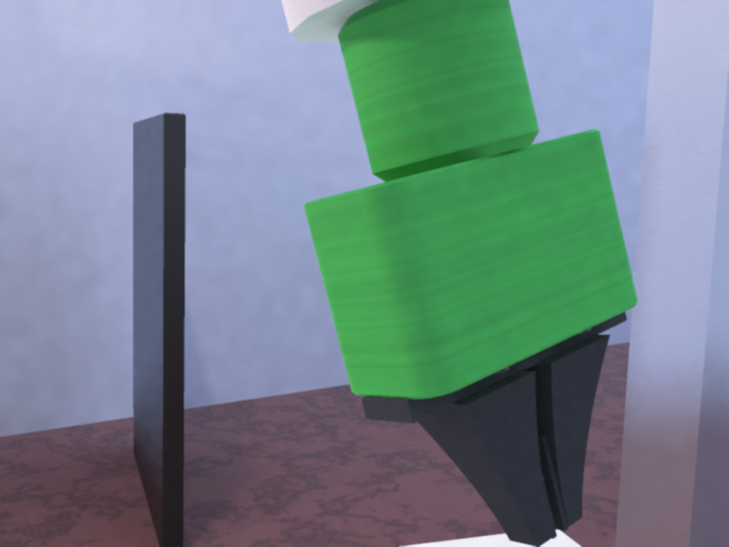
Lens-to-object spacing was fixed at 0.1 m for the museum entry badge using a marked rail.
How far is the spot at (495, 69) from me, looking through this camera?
Roughly 0.222 m.
